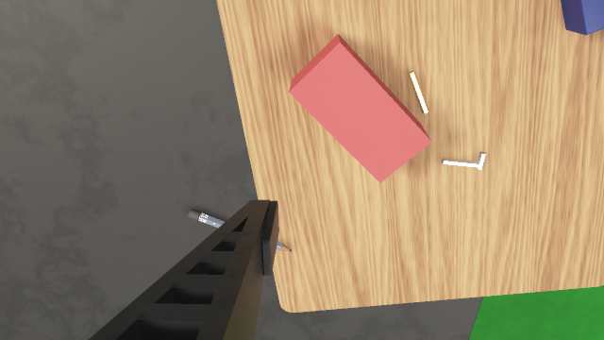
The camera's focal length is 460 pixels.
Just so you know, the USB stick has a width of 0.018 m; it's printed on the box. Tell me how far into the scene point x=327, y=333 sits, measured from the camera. 0.519 m.
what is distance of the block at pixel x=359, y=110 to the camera 0.36 m.
